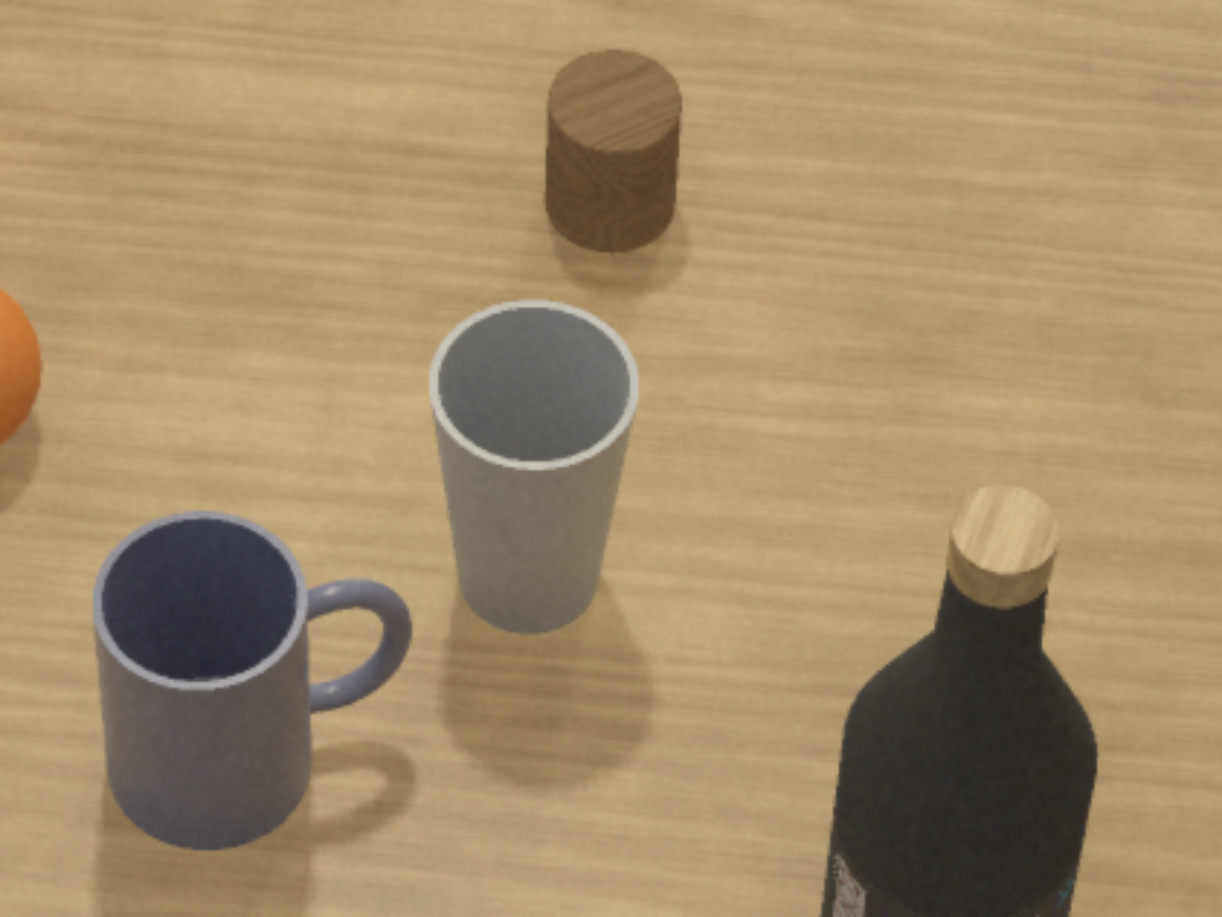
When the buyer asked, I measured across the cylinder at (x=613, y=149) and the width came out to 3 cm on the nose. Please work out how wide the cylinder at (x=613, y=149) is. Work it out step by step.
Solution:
True span = 3.0 cm, as given
So the width is 3.0 cm.
